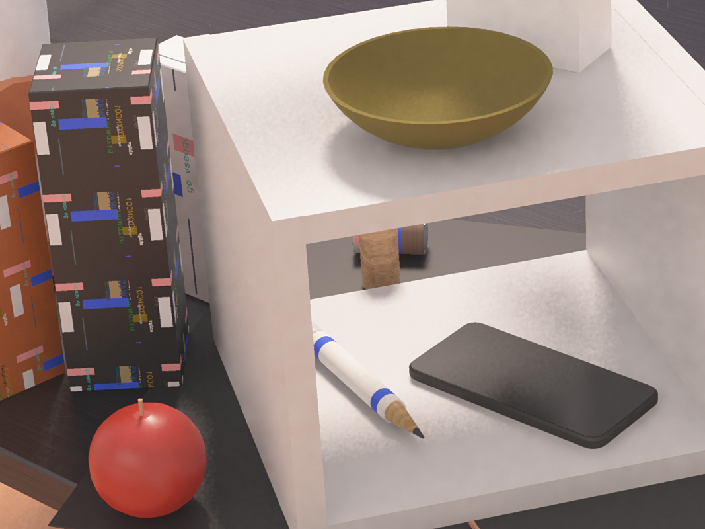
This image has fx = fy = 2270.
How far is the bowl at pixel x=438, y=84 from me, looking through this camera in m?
1.3 meters
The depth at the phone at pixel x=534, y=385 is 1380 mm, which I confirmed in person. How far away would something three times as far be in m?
4.14 meters
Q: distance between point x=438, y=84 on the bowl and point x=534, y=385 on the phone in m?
0.2 meters
